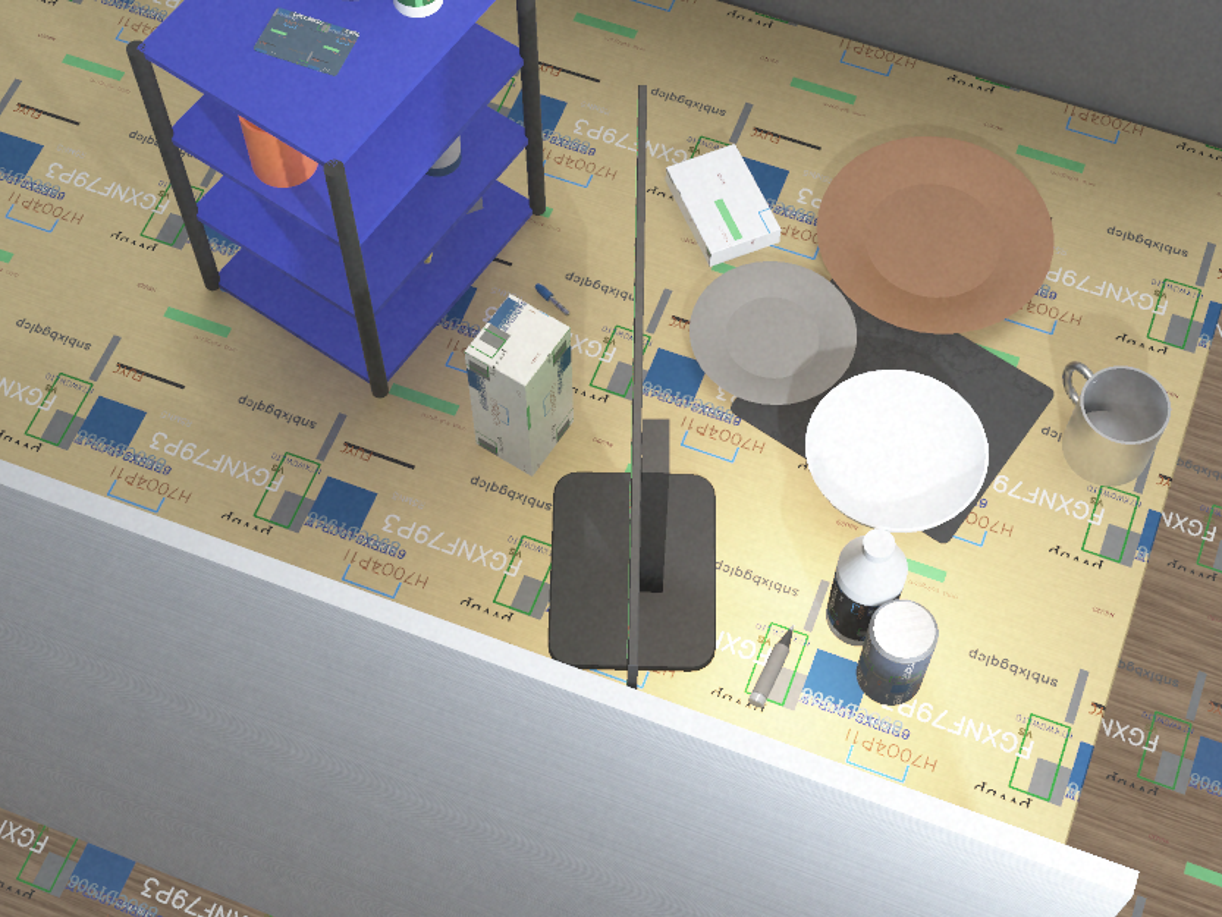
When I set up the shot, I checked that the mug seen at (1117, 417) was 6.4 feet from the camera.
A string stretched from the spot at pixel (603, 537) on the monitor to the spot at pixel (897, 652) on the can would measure 1 foot.
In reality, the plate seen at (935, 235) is 0.8 feet wide.
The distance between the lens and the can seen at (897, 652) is 5.7 feet.
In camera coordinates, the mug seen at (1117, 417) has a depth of 6.4 feet.
